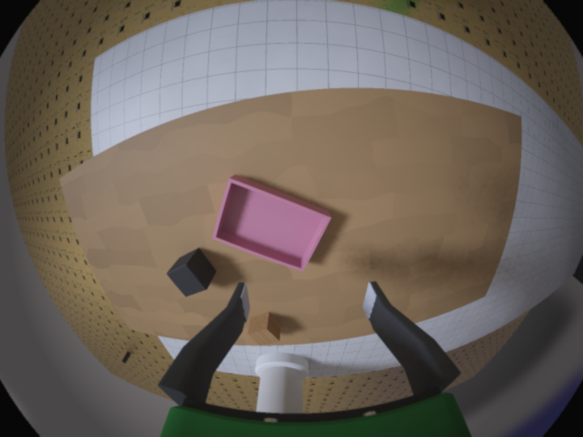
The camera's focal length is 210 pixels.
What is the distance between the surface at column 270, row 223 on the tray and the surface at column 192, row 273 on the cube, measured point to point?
about 9 cm
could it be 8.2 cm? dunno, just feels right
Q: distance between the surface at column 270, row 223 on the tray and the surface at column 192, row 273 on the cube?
about 9 cm
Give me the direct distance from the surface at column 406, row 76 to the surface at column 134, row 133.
about 27.6 cm
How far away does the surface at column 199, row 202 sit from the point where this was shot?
about 18.8 cm
